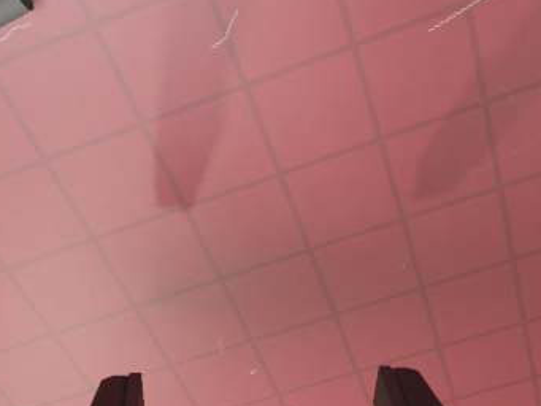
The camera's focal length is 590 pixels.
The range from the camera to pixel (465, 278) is 13.7 cm.
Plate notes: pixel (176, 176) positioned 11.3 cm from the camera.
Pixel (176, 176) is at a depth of 11.3 cm.
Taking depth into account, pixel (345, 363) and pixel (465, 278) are 3.5 cm apart.
